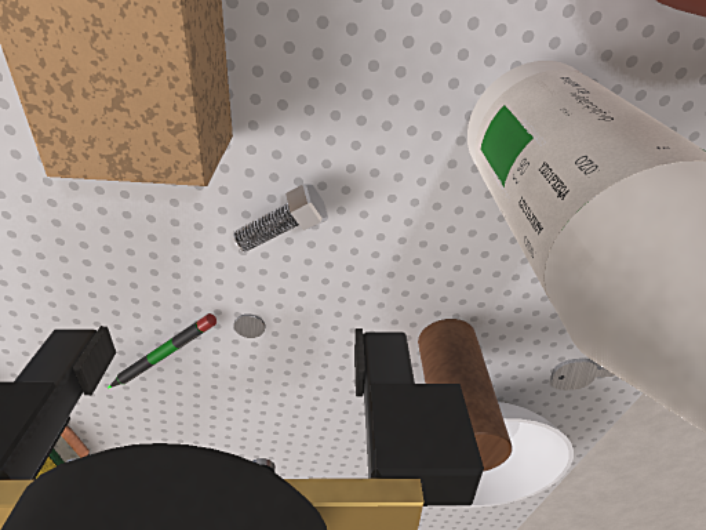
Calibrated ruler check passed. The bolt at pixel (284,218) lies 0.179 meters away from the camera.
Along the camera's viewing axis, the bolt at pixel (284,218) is 0.179 meters out.
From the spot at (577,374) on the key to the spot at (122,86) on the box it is 0.252 meters.
